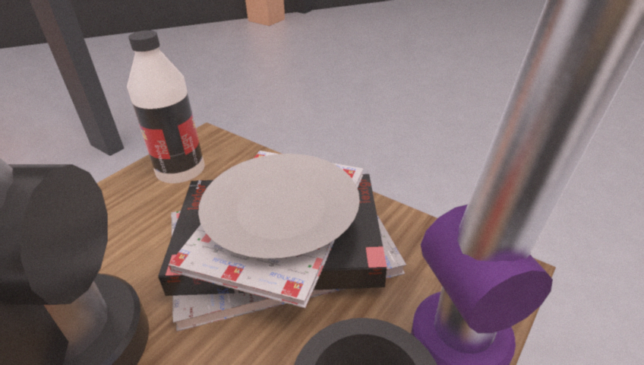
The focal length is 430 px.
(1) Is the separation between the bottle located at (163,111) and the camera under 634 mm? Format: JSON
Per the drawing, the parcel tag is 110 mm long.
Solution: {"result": true}
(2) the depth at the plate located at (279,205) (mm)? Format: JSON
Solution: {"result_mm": 431}
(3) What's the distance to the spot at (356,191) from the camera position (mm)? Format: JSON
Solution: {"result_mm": 427}
